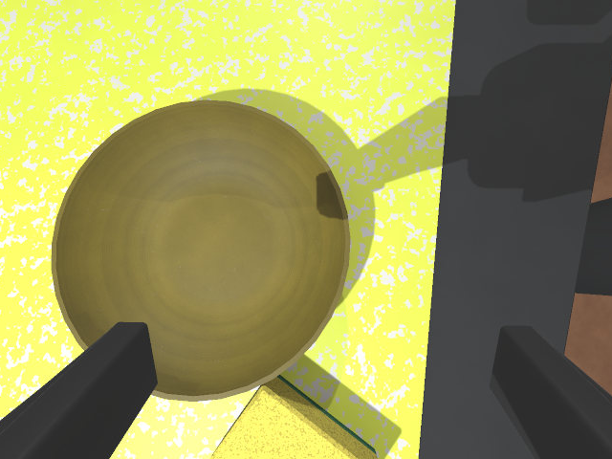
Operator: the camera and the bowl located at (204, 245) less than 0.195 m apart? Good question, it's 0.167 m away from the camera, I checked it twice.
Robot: yes
